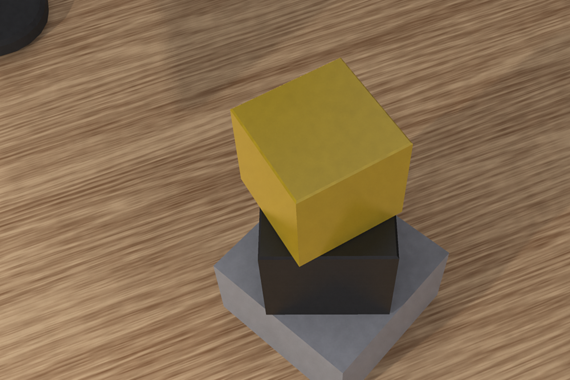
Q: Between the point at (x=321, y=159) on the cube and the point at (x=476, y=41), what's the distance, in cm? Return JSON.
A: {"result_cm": 20.5}
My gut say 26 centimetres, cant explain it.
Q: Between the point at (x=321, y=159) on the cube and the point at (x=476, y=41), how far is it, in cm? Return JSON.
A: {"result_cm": 20.5}
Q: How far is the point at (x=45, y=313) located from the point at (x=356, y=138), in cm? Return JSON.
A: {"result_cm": 16.8}
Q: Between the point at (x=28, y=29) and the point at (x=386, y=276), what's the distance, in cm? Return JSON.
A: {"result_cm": 24.1}
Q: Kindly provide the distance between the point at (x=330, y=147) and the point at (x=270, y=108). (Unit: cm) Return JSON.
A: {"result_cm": 2.2}
